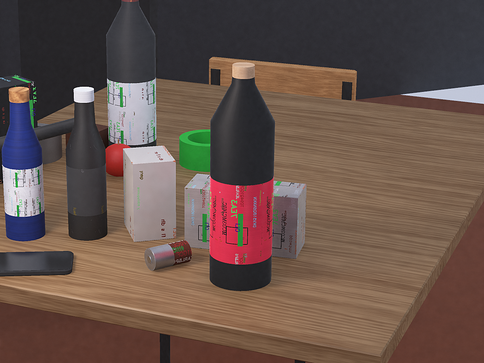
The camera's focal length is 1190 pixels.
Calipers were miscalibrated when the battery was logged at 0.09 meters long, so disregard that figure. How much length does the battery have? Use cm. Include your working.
Depth ≈ 171.5 cm
Edges: (144, 260), (190, 250)
Span in the image = √((190 − 144)² + (260 − 250)²) = 47 px
True span = depth × span in the image ÷ focal length = 171.5 × 47 ÷ 1190 = 6.8 cm
